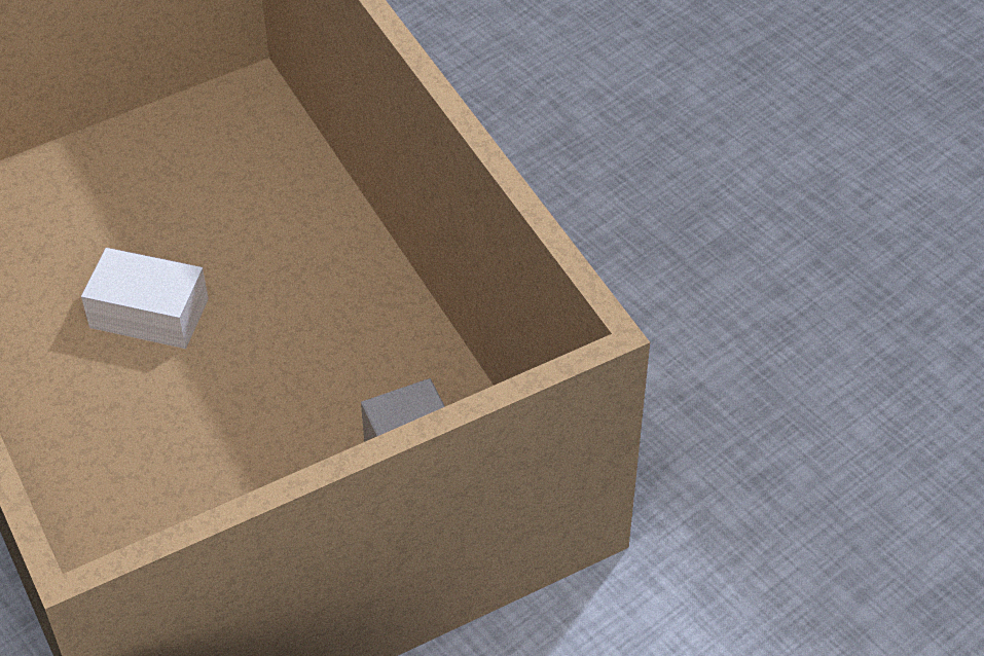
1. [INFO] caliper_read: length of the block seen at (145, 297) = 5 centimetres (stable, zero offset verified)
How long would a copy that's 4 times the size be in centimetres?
It works out to 20 centimetres.
